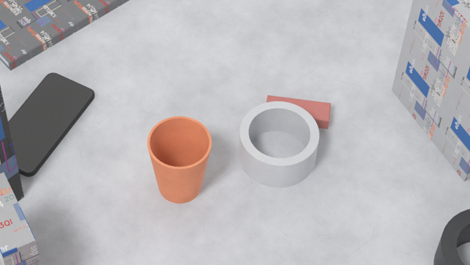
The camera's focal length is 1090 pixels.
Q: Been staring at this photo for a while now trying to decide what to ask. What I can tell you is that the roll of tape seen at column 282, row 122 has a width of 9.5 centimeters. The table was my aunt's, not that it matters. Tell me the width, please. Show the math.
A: Actual size ≈ 9.5 cm (as stated)
No estimate is needed, so the answer is 9.5 cm.
